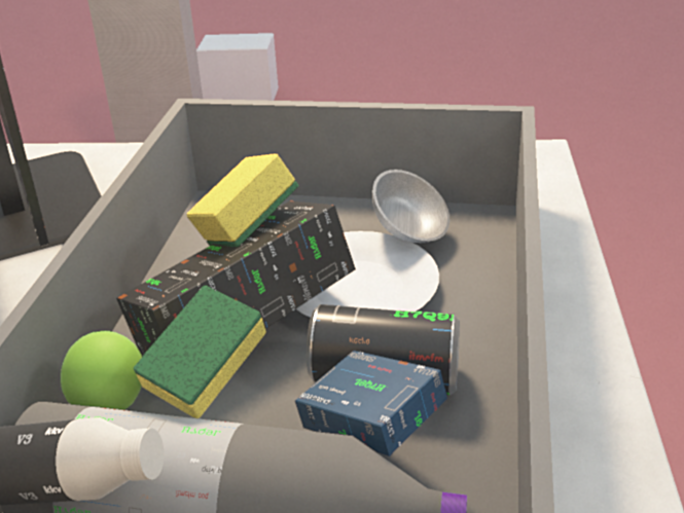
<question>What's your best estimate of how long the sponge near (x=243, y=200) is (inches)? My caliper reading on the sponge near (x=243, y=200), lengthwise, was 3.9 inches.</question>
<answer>3.9</answer>
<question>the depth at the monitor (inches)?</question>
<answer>42.9</answer>
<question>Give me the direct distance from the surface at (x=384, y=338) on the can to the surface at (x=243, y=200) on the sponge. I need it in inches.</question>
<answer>6.9</answer>
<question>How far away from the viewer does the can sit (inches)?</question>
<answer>27.1</answer>
